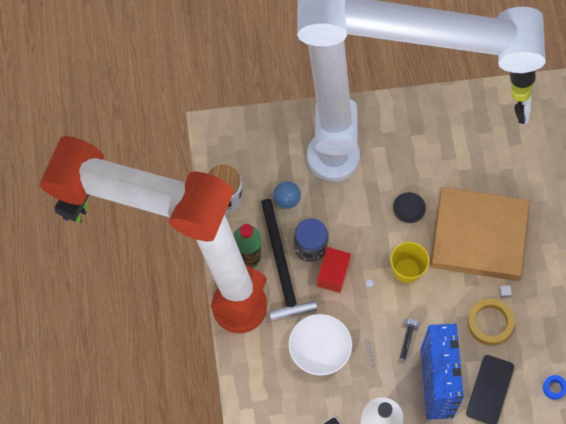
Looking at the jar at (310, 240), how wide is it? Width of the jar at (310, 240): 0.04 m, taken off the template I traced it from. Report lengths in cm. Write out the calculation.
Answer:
Actual size ≈ 4.0 cm (given)
So the width is 4.0 cm.
